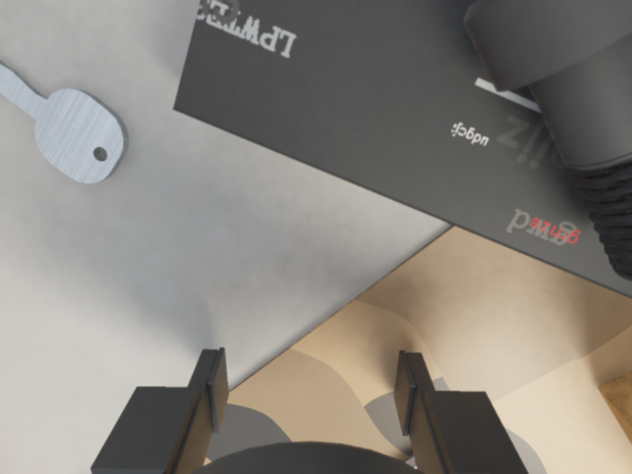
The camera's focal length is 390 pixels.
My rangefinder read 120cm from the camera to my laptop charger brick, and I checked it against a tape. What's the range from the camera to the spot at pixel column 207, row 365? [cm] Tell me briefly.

The depth is 11cm.

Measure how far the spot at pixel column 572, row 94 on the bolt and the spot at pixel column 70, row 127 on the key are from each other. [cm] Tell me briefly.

I get 11.4cm.

